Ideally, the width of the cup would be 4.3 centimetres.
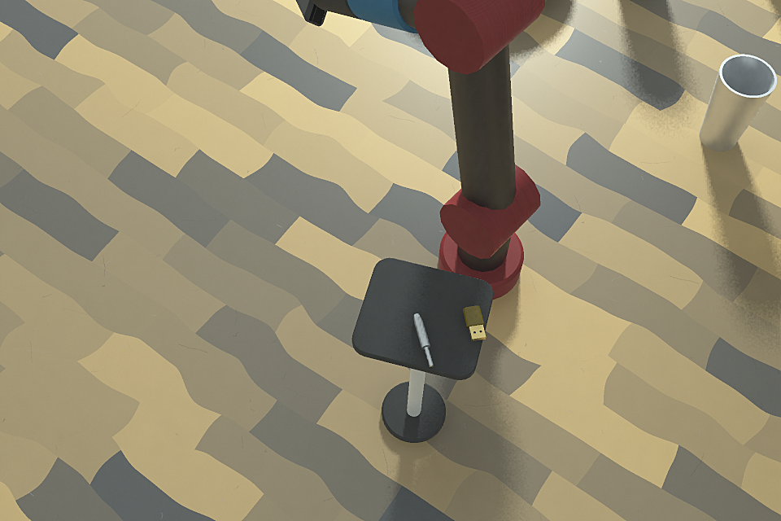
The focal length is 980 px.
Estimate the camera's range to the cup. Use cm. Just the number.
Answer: 112.8
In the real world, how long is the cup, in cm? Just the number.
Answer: 12
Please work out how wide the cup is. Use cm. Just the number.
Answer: 5.8
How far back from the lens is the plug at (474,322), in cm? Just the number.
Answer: 82.4
